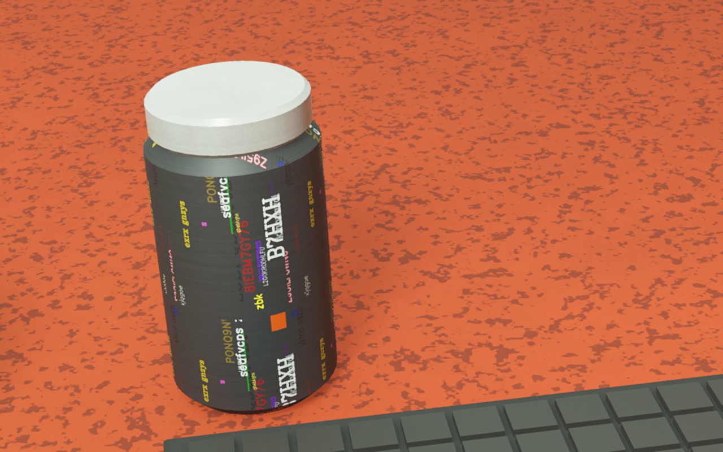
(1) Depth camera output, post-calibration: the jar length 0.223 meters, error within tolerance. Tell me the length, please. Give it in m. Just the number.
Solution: 0.223
